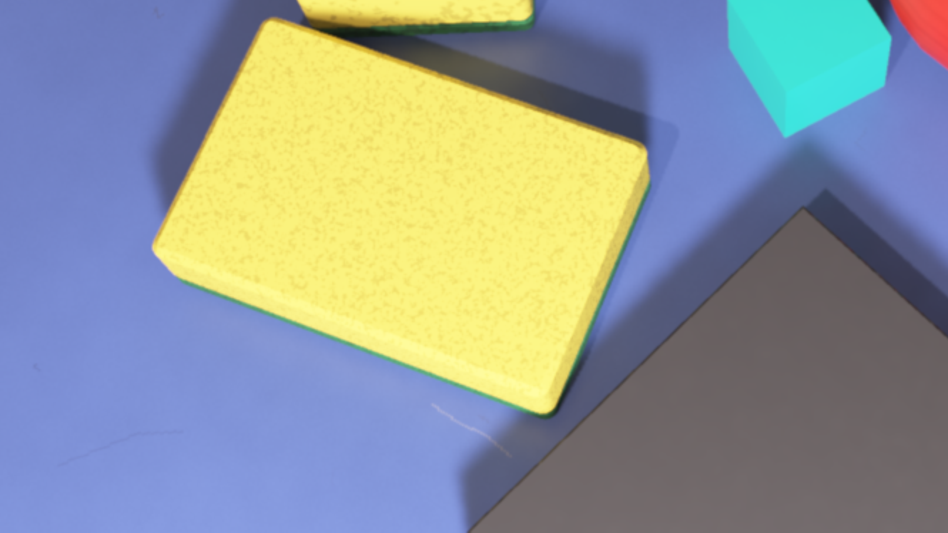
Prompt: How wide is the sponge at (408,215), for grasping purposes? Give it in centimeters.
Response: 7

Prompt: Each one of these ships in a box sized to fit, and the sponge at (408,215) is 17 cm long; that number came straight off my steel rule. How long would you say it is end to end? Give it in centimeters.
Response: 17

